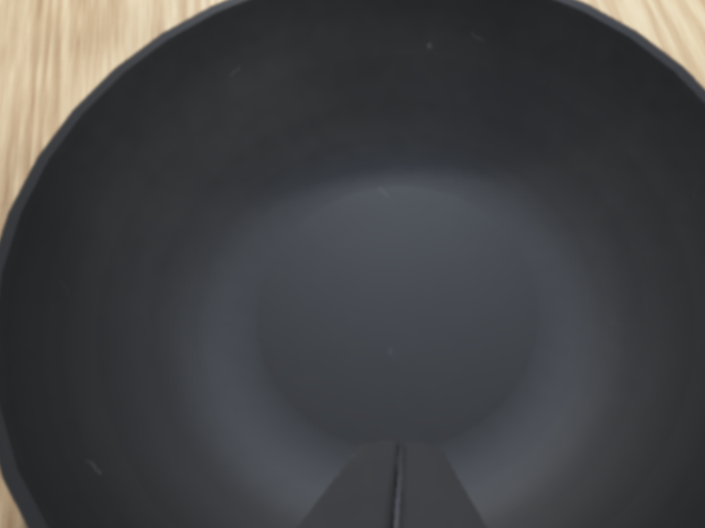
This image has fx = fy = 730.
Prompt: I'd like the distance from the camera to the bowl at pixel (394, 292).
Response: Around 196 mm

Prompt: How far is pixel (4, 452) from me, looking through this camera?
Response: Around 150 mm

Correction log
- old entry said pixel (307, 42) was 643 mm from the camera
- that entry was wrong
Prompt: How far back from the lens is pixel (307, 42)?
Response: Around 208 mm

